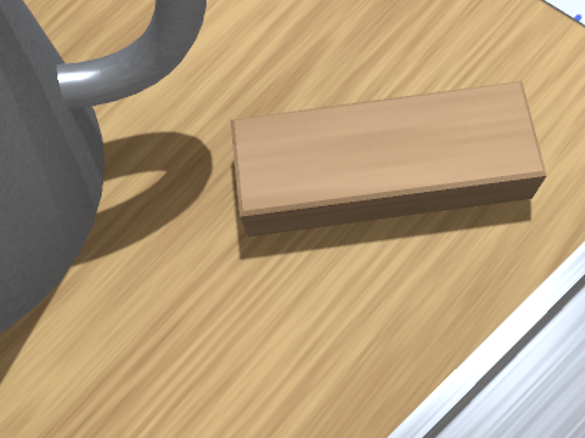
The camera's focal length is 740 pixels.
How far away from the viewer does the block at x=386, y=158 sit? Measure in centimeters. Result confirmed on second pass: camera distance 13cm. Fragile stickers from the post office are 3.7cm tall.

13cm

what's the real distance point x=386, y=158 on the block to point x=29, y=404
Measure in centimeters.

7.7cm

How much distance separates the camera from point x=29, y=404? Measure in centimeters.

13.3cm

